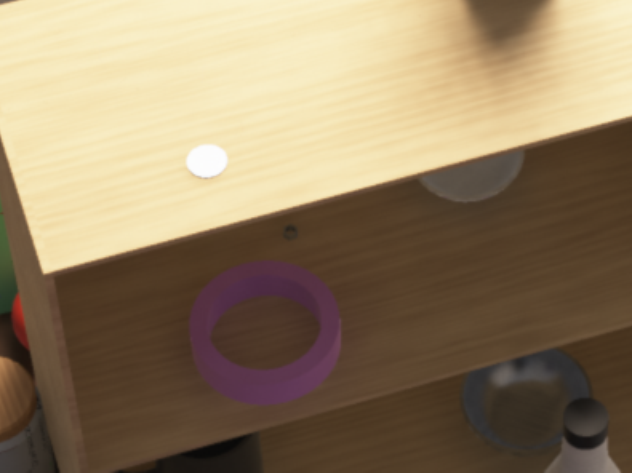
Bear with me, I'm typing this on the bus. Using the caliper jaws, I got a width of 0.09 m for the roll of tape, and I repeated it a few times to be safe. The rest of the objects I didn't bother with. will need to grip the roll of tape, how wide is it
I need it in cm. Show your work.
Actual size: about 9.0 cm (your figure)
There's nothing to calculate: the width is 9.0 cm.
